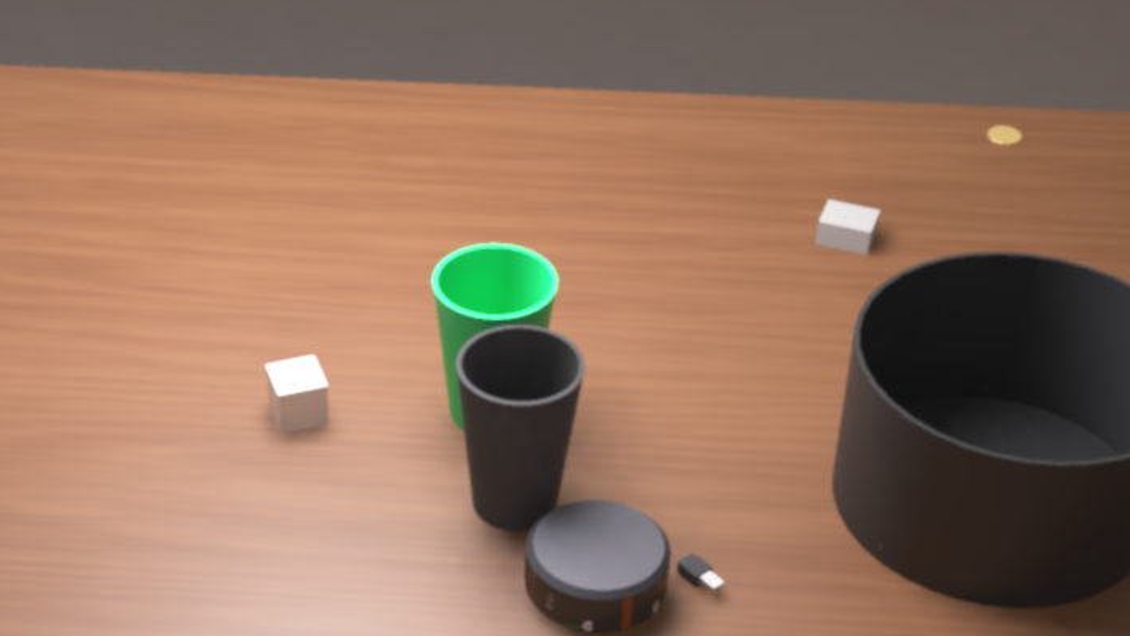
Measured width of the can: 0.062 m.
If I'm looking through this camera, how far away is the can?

approximately 0.881 m

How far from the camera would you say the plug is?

approximately 0.903 m

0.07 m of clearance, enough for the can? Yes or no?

yes

